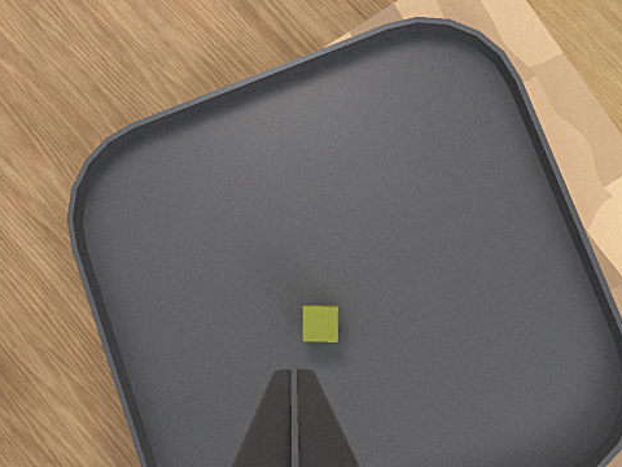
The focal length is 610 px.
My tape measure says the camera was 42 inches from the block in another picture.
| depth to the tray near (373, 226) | 15 inches. |
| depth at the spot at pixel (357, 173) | 15 inches. |
